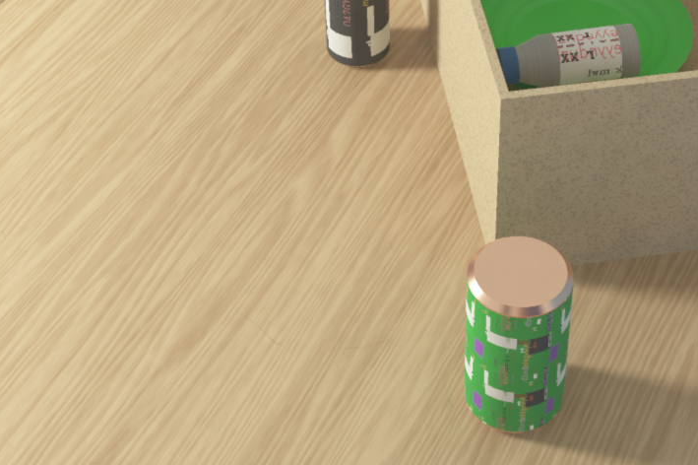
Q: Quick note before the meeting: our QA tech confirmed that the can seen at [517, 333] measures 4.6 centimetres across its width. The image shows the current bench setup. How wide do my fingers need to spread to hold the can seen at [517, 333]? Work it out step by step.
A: Physical size = 4.6 cm (your figure)
There's nothing to calculate: the width is 4.6 cm.
